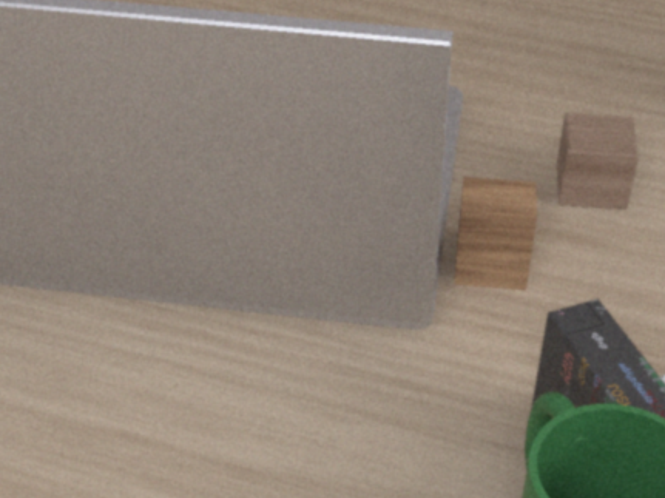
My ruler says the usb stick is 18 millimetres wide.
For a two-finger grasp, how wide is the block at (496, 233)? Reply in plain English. The width across the block at (496, 233) works out to 39 millimetres.
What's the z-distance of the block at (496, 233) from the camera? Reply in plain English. The camera sees the block at (496, 233) at a depth of 670 millimetres.
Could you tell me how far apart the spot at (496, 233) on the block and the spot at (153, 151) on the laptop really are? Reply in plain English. A string stretched from the spot at (496, 233) on the block to the spot at (153, 151) on the laptop would measure 196 millimetres.
